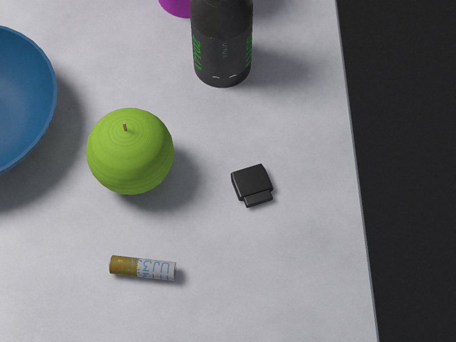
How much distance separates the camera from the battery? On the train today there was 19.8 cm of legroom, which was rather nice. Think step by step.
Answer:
Actual size ≈ 1.3 cm
Edges: (141, 276), (143, 259)
Size in the image = sqrt((143 - 141)^2 + (276 - 259)^2) = 17 px
Focal length ≈ 790 px
Depth = focal length * actual size / size in the image = 790 * 1.3 / 17 = 60.4 cm
